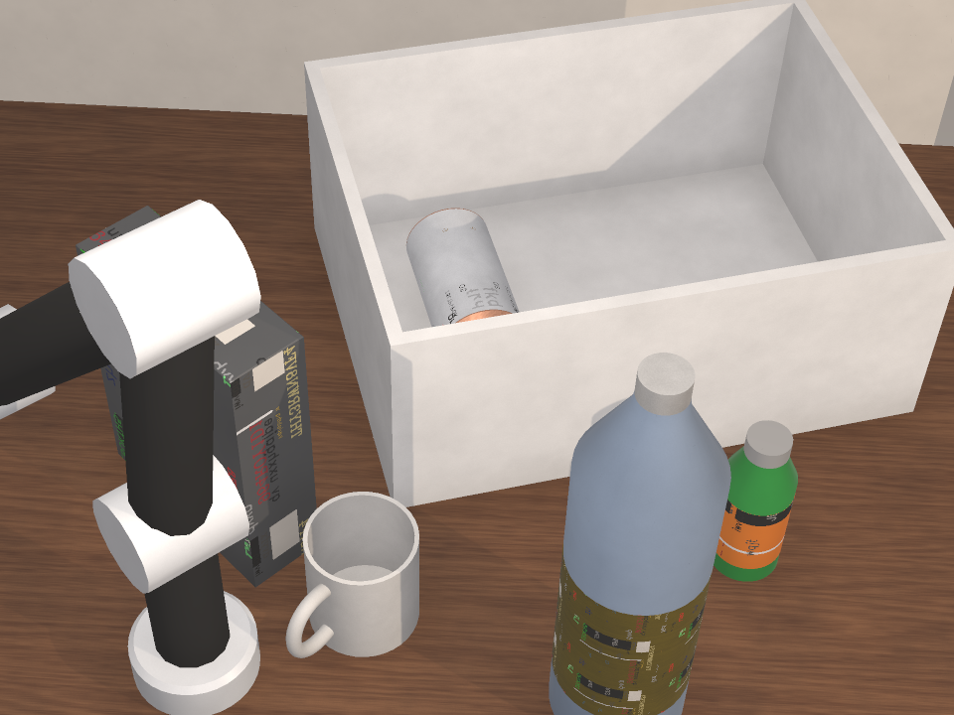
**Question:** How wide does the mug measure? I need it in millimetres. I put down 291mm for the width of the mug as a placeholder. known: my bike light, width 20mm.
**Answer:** 72

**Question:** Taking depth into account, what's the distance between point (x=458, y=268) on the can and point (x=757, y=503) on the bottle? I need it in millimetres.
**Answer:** 305

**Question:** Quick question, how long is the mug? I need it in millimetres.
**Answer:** 107

